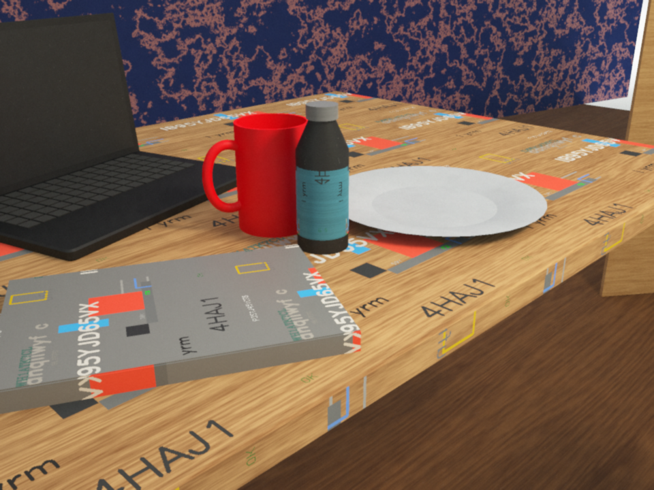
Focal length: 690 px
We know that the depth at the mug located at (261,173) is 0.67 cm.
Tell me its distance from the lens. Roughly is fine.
That 0.67 cm doesn't fit this picture. I'd estimate 0.67 m.

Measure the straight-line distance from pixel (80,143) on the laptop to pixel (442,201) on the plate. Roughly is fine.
Looks like 0.47 m.

